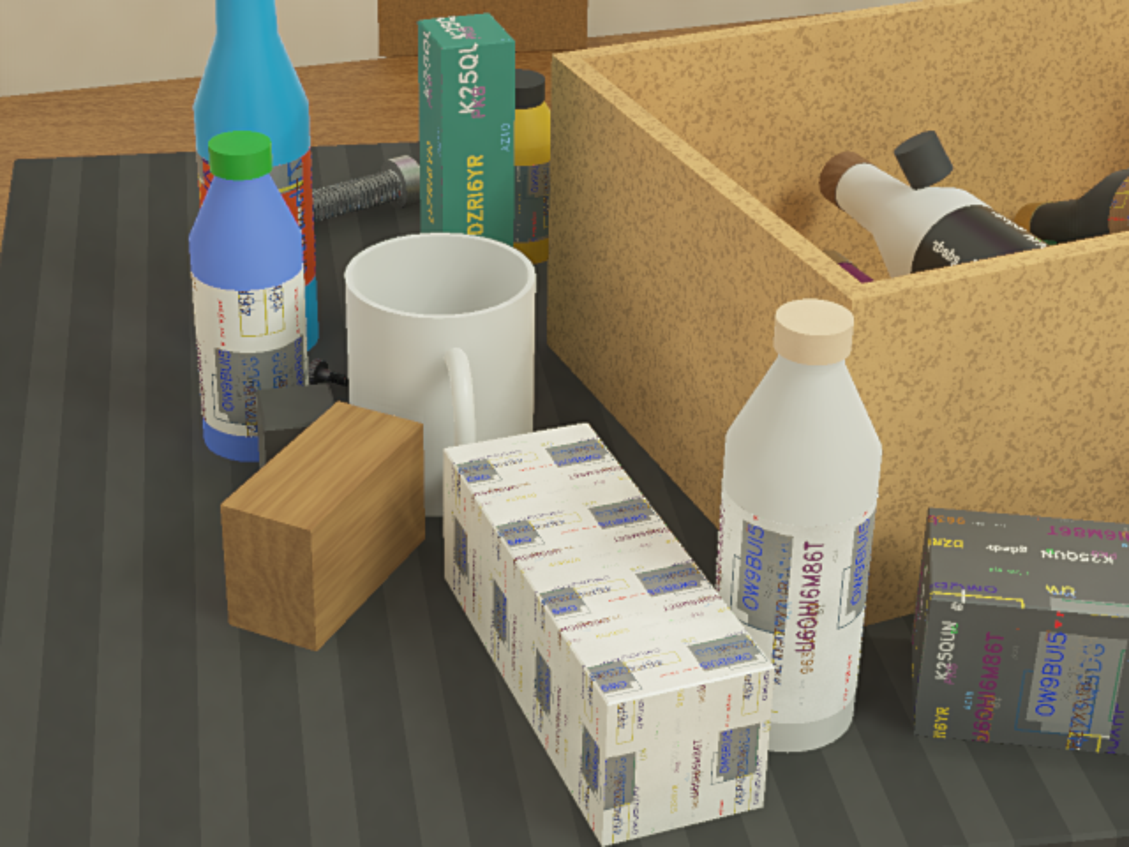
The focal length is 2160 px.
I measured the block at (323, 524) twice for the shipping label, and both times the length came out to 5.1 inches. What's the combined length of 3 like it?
Going by the figure you gave, it's 15.3 inches.
